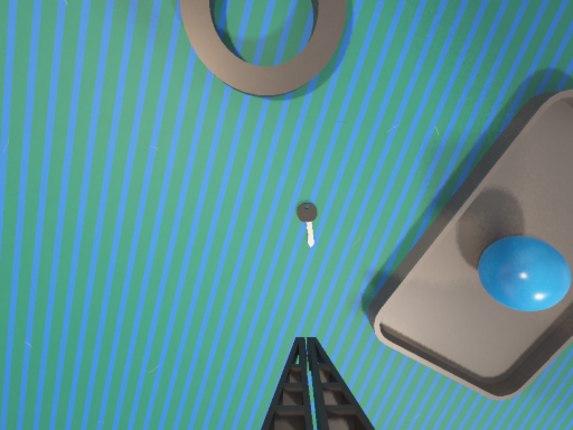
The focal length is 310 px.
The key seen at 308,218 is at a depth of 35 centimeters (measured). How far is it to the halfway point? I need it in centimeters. 17.5
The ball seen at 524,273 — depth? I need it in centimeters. 31
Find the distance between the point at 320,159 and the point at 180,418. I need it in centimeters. 39.6
